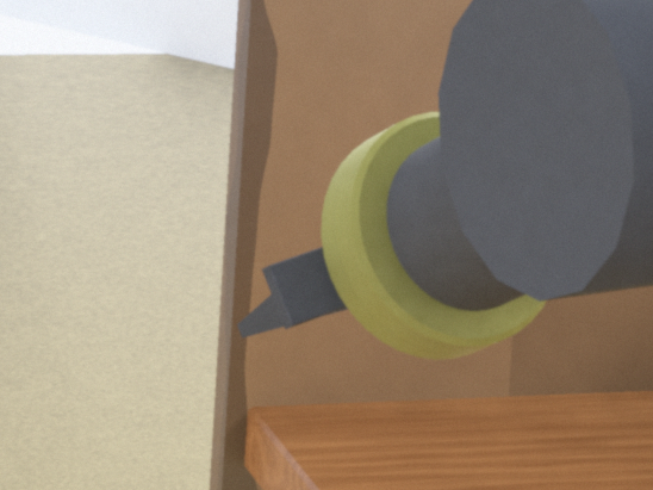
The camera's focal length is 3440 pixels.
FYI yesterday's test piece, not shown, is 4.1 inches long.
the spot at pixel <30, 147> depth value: 196 inches
